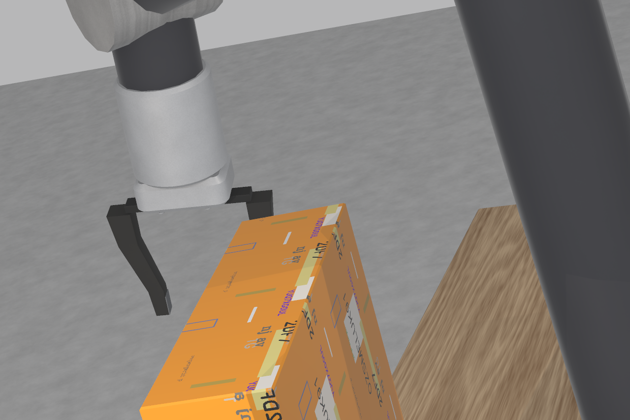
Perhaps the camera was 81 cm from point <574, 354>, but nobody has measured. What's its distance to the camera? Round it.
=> Approx. 64 cm
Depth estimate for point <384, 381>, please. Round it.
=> Approx. 71 cm
